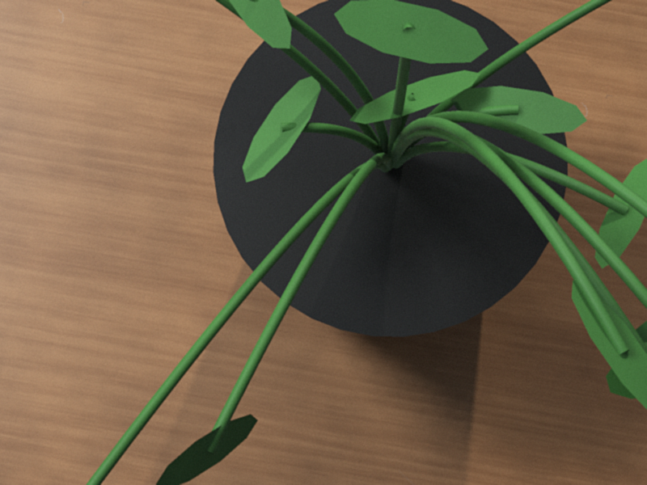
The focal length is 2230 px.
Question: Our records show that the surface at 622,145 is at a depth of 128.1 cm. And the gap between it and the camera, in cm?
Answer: 128.1

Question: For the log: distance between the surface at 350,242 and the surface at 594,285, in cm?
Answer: 32

